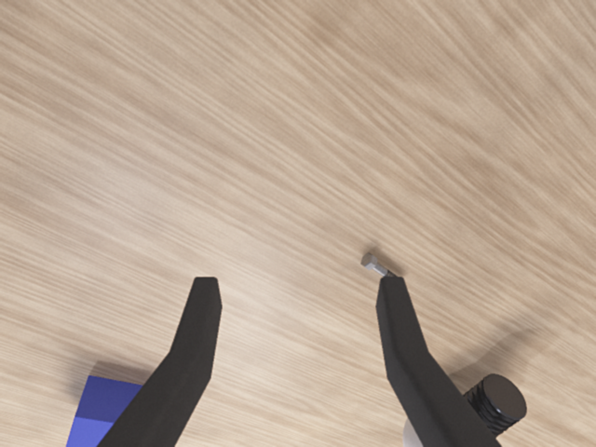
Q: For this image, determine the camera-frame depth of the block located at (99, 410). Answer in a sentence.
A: That's 9.6 inches.
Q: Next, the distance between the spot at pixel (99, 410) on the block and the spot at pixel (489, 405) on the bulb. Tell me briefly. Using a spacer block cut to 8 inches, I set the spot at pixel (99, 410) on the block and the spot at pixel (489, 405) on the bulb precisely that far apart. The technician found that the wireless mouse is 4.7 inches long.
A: 8 inches, as you mentioned.
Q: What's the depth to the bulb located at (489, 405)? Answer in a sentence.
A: That's 9.2 inches.
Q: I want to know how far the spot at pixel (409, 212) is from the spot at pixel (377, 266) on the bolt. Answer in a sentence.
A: I get 1.1 inches.
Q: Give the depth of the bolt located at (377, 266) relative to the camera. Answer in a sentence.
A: The depth is 7.9 inches.
